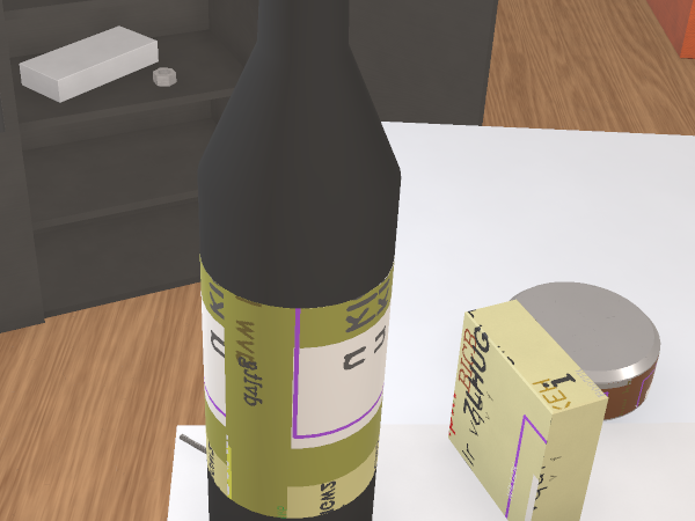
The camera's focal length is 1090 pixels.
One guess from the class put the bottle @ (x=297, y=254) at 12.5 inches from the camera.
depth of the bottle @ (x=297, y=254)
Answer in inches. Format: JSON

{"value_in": 15}

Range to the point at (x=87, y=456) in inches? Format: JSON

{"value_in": 60.8}

